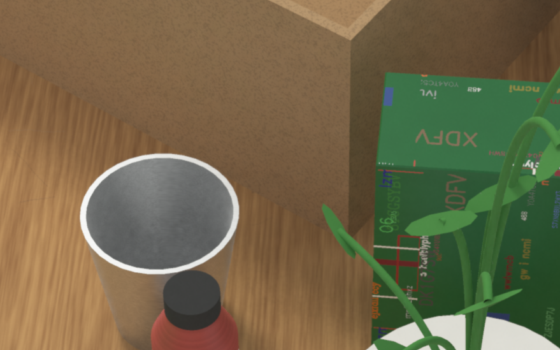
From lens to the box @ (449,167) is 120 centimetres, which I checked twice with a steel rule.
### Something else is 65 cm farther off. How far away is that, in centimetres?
185 cm.

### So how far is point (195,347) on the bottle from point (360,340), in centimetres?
Approx. 15.3 cm.

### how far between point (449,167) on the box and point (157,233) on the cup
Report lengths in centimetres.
Approx. 22.6 cm.

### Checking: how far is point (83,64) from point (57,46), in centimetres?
Approx. 2.1 cm.

